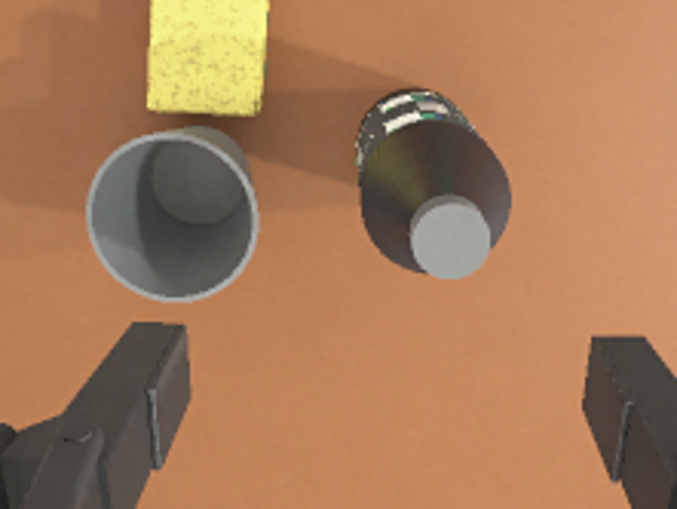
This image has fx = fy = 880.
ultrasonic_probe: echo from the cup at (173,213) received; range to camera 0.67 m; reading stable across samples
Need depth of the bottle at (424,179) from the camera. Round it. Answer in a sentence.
That's 0.46 m.
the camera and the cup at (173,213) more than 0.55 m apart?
Yes
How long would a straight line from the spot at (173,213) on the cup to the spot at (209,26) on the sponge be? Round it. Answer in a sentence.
It comes to 0.15 m.
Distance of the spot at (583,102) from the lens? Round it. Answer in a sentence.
The camera is 0.65 m from the spot at (583,102).
